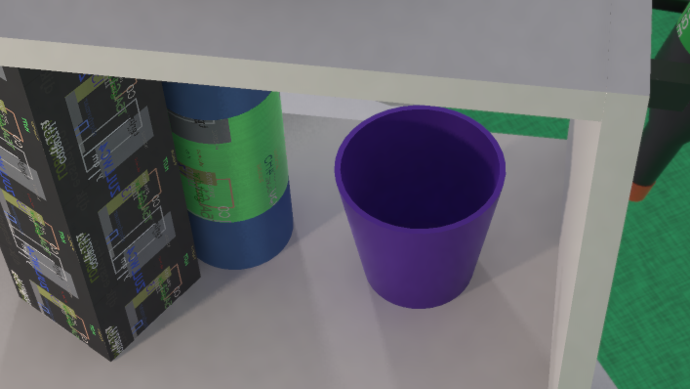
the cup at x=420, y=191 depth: 70.6 centimeters
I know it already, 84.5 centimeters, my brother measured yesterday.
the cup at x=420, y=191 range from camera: 84.5 centimeters
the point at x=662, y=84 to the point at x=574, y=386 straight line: 44.9 centimeters
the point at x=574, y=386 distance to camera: 64.5 centimeters
